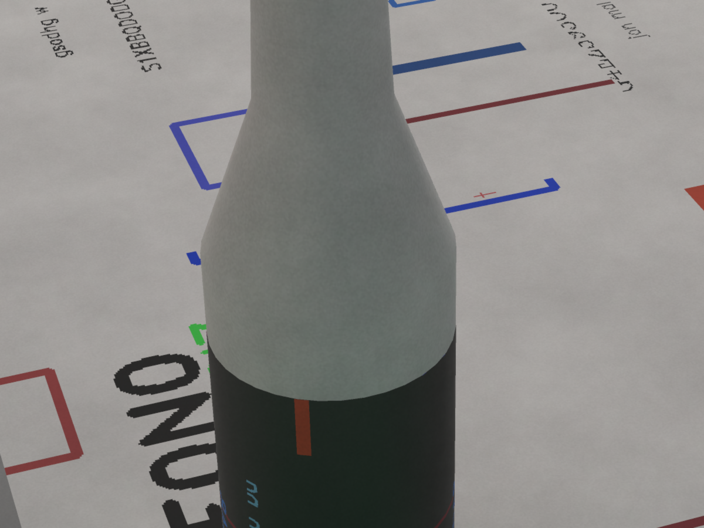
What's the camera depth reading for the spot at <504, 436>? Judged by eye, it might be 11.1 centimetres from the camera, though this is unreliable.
About 60.3 centimetres.
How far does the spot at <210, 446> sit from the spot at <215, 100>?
About 22 centimetres.
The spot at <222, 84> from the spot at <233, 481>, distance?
About 35.2 centimetres.
